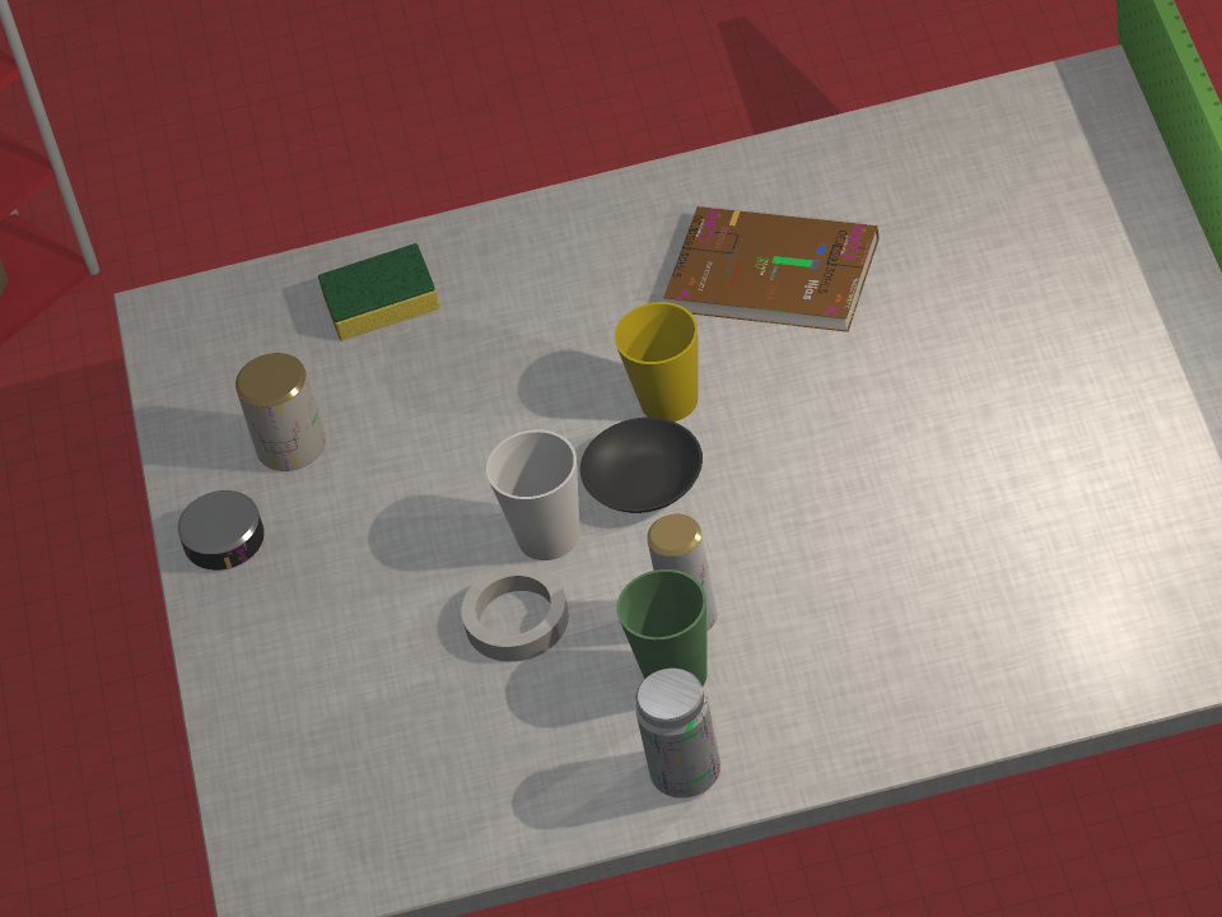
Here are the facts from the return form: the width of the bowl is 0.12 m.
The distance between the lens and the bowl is 3.93 m.
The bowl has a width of 0.12 m.
